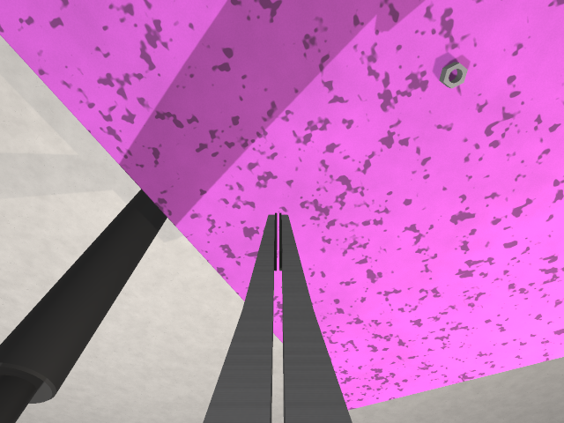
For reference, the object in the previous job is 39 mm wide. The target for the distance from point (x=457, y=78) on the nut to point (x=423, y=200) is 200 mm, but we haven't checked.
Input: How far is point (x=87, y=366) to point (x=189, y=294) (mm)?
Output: 789
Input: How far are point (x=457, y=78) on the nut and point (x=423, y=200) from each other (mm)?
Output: 92
